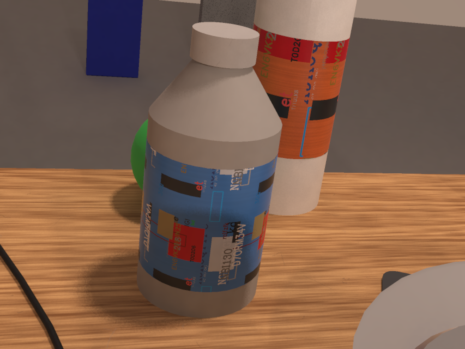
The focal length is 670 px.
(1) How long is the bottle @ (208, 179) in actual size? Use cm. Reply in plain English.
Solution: It's about 14 centimeters long.
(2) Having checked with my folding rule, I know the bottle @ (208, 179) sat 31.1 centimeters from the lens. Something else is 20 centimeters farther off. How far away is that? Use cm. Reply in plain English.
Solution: It works out to 51.1 centimeters.
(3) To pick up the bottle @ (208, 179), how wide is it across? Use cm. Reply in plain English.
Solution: 6.4 centimeters
